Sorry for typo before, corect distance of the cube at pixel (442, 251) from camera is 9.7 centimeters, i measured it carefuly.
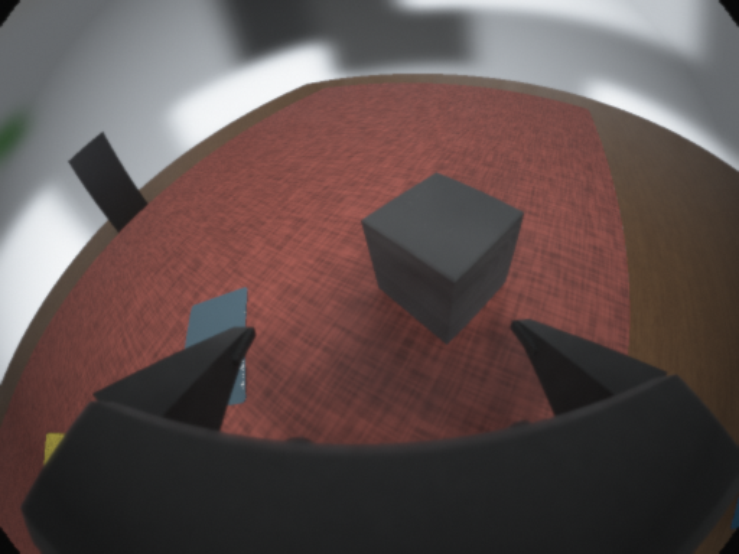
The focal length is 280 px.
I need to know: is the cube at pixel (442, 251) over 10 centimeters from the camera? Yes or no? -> No
